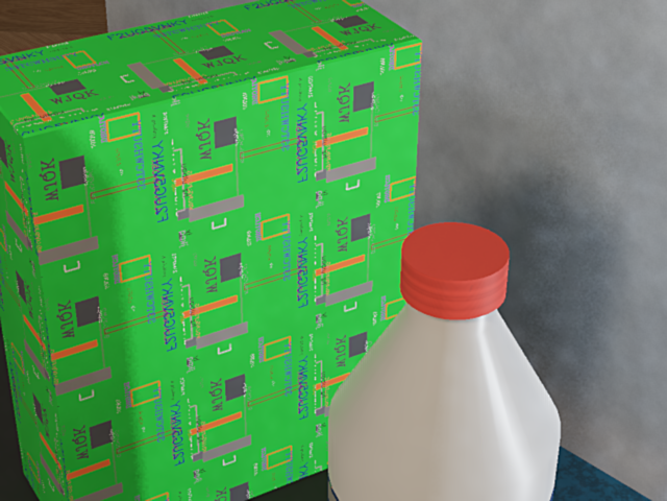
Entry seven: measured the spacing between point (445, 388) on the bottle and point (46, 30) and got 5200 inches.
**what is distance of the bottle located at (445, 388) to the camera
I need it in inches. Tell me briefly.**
Maybe 15.1 inches.

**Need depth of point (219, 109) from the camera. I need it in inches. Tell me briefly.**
Roughly 18.9 inches from the viewpoint.

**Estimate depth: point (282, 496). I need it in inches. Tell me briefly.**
Its depth is about 23 inches.

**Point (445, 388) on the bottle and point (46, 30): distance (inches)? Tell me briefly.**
I think there's been a mix-up: it looks like 135.9 inches, not 5200 inches.

